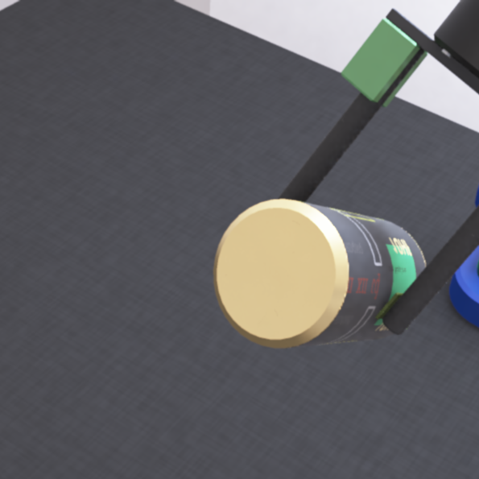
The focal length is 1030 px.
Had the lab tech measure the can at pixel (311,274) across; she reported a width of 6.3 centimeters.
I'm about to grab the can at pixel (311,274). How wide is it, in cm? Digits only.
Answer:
6.3
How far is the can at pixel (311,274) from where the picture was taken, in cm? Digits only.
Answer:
44
